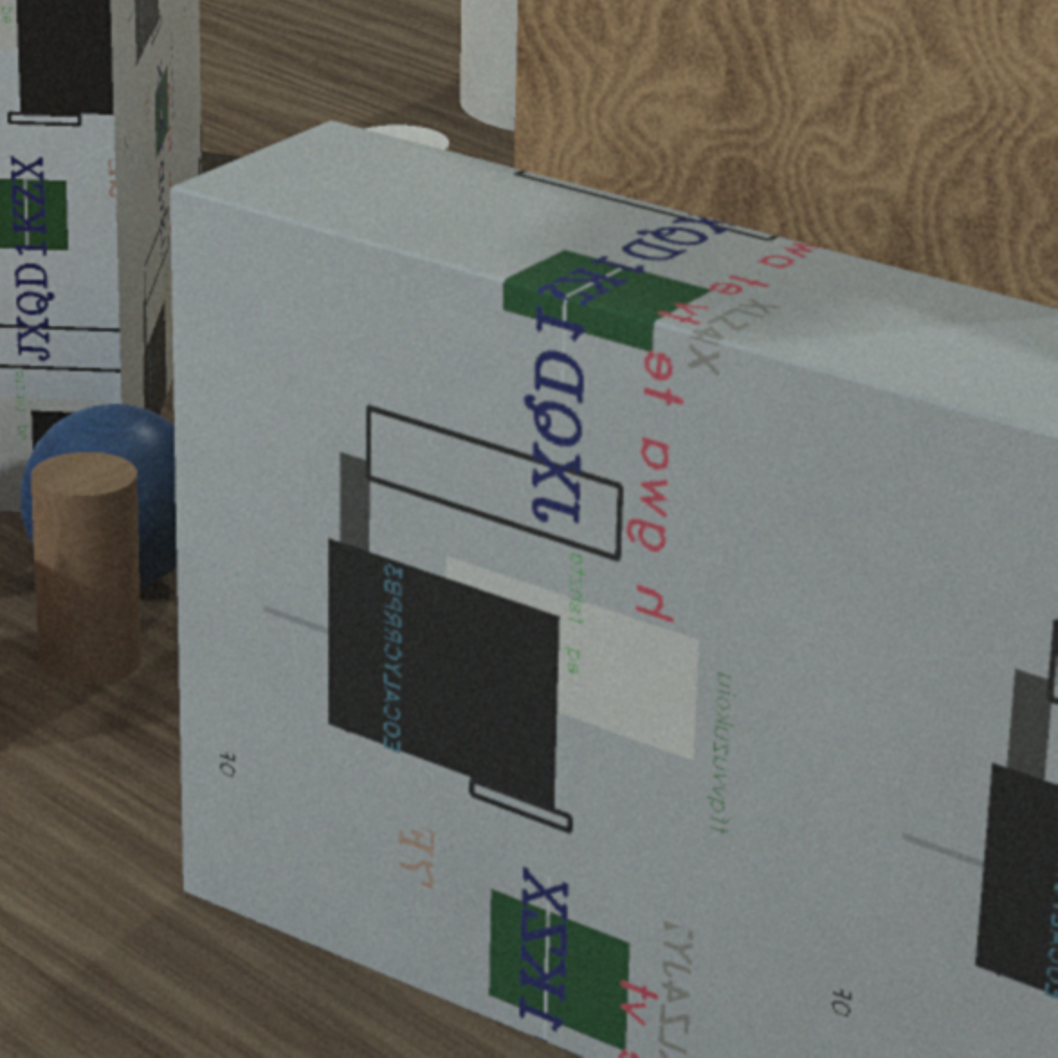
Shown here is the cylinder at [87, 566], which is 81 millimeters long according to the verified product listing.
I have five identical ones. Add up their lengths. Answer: 405 millimeters.
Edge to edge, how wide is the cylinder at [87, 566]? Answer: 36 millimeters.
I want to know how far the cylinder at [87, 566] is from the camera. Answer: 1316 millimeters.
